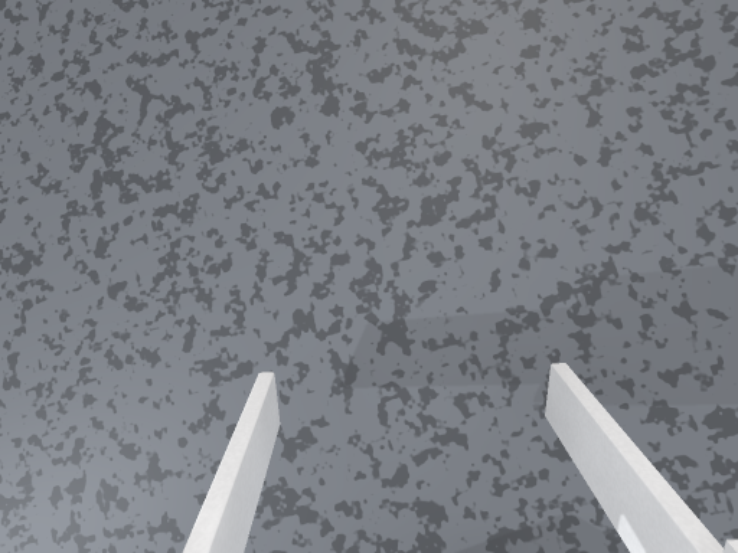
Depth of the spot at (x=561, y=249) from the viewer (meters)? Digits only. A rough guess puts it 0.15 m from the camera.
0.124

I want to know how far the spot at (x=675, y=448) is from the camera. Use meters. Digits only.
0.113

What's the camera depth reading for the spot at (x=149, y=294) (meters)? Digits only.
0.139

